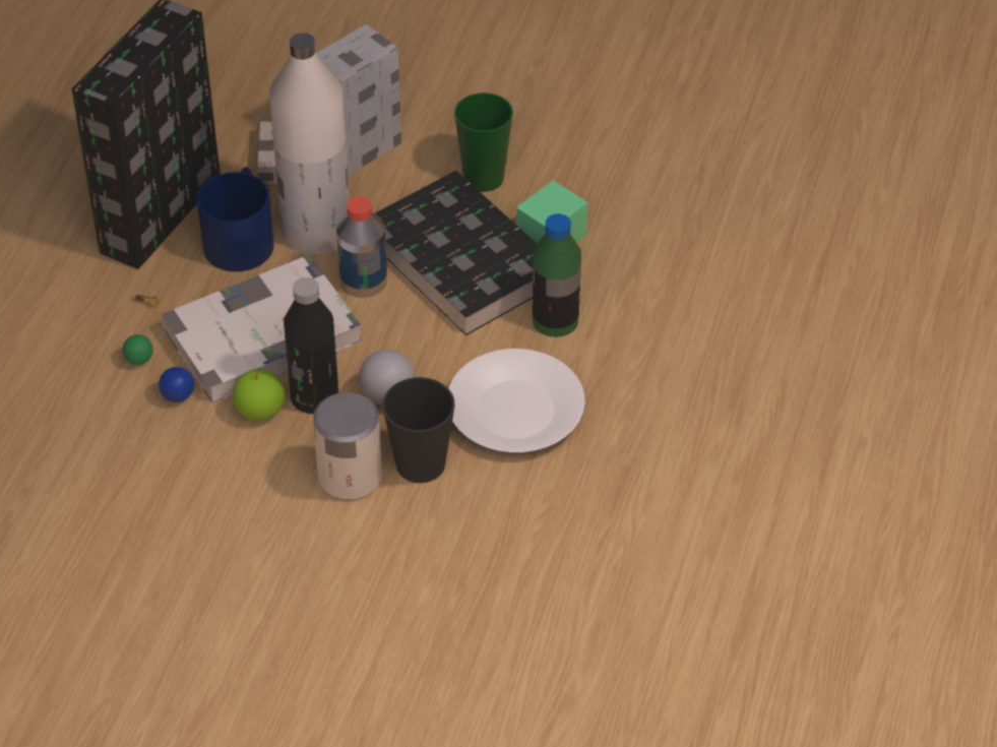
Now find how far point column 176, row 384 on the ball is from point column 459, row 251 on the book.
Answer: ~0.4 meters
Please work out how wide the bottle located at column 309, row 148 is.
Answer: ~0.09 meters
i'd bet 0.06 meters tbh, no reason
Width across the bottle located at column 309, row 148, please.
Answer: ~0.09 meters
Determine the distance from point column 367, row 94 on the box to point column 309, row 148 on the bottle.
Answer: ~0.19 meters
